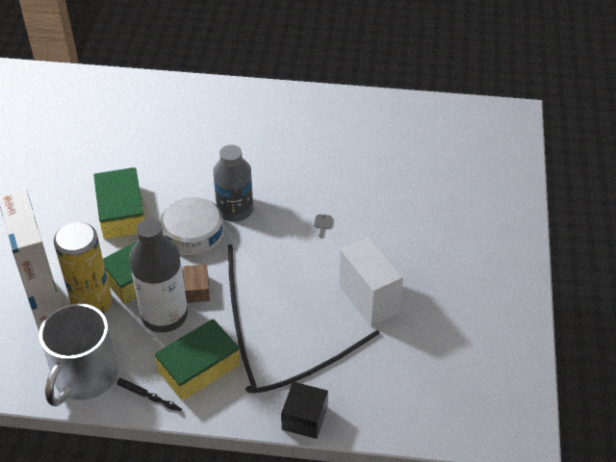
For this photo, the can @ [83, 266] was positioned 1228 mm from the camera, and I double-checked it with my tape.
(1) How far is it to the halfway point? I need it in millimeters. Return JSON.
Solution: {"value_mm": 614}
